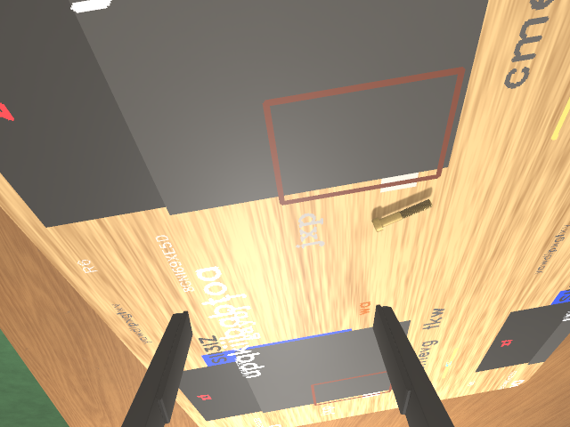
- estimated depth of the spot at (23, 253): 177 millimetres.
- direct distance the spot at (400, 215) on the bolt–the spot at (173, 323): 129 millimetres.
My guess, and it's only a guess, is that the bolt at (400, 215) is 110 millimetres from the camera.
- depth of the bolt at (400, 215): 184 millimetres.
